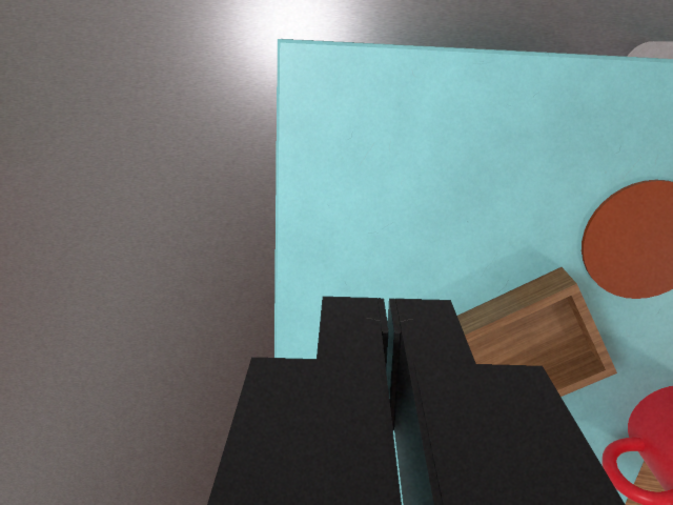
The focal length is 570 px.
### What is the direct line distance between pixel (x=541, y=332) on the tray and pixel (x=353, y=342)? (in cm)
34.8 cm

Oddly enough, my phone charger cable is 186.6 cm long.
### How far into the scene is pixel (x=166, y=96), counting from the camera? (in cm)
100.3 cm

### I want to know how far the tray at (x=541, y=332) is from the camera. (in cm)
41.6 cm

